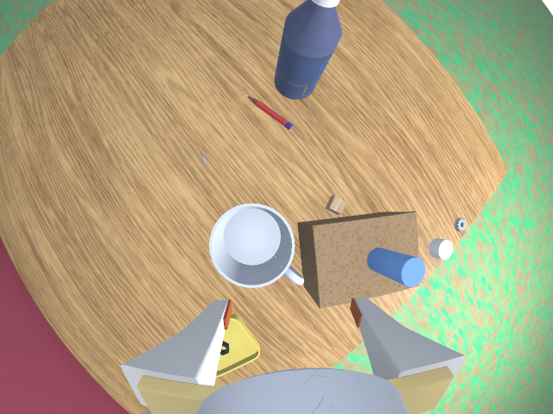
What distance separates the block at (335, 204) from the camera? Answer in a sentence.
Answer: The z-distance from the camera to the block at (335, 204) is 0.37 m.
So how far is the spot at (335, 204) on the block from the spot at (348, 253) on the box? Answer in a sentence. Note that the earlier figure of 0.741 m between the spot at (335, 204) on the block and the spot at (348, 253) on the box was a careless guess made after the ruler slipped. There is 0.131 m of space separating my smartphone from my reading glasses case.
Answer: Between the spot at (335, 204) on the block and the spot at (348, 253) on the box, the distance is 0.097 m.
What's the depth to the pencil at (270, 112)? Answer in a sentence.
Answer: In camera coordinates, the pencil at (270, 112) has a depth of 0.376 m.
